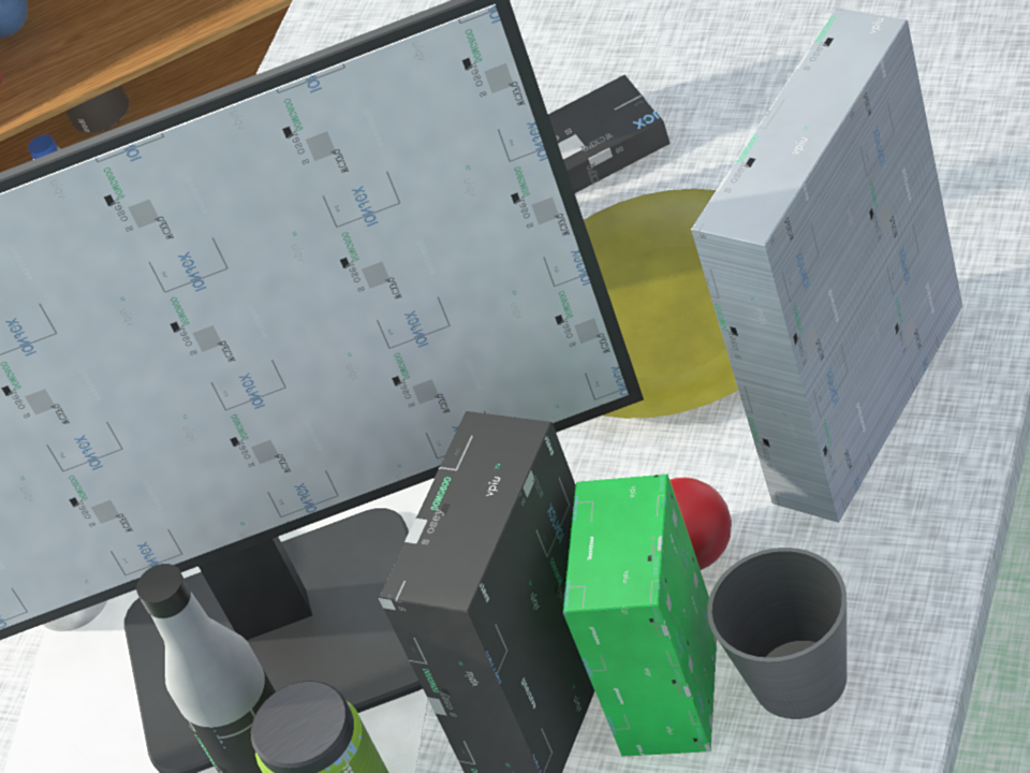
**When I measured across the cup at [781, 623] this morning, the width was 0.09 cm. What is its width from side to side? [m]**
I think there's been a mix-up: it looks like 0.09 metres, not 0.09 cm.

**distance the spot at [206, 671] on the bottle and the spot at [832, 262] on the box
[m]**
0.48 metres

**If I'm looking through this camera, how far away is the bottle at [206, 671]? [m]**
1.65 metres

